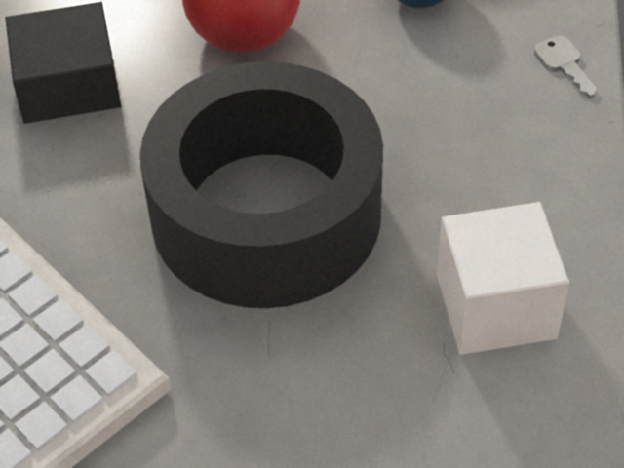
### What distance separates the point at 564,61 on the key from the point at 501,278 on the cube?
Approximately 7.2 inches

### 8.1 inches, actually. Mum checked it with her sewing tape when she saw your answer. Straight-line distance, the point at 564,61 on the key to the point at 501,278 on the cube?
8.1 inches

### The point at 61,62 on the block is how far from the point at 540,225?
Approximately 11.4 inches

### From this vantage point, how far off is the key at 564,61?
Approximately 32.9 inches

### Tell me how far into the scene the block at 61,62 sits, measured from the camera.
Approximately 31.4 inches

